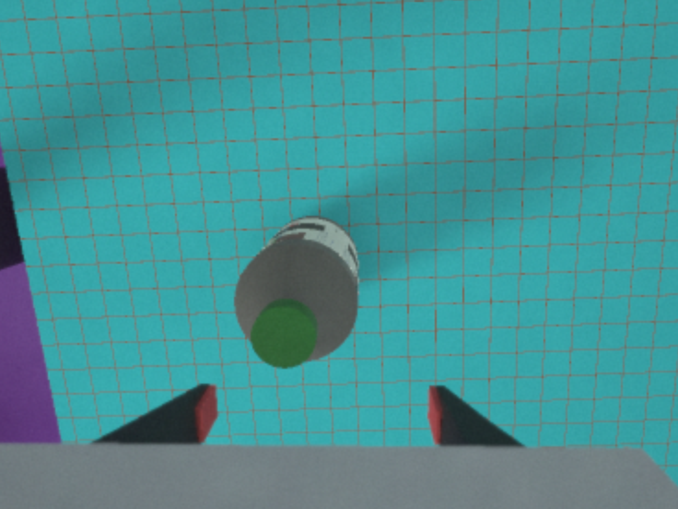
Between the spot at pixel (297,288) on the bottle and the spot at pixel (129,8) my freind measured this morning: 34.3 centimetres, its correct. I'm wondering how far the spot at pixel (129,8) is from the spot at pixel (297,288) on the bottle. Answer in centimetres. 34.3 centimetres.
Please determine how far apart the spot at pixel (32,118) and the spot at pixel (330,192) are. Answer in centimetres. 30.5 centimetres.
